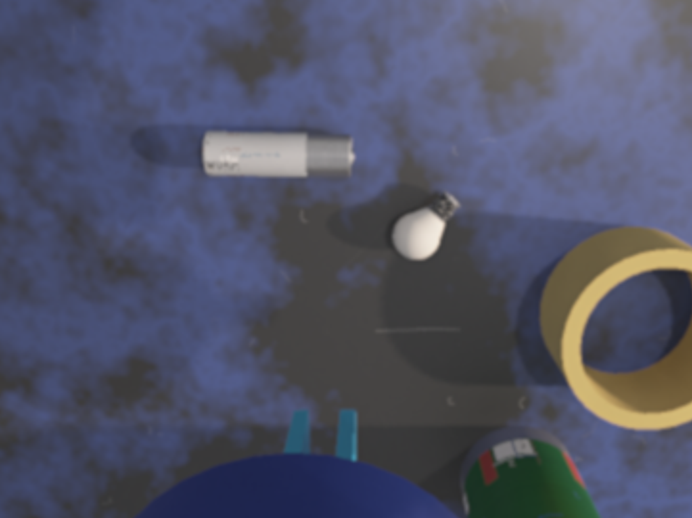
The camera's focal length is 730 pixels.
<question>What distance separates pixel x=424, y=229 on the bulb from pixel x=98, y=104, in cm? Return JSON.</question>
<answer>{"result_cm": 17.2}</answer>
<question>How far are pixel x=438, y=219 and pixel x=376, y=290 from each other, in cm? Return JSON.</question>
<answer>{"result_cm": 5.5}</answer>
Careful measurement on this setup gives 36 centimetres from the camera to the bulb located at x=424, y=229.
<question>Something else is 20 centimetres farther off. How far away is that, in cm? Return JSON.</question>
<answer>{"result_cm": 56}</answer>
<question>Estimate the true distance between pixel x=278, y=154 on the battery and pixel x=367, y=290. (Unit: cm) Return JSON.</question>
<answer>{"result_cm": 8.9}</answer>
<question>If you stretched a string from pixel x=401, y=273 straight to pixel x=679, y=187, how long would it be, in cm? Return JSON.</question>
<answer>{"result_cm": 15.1}</answer>
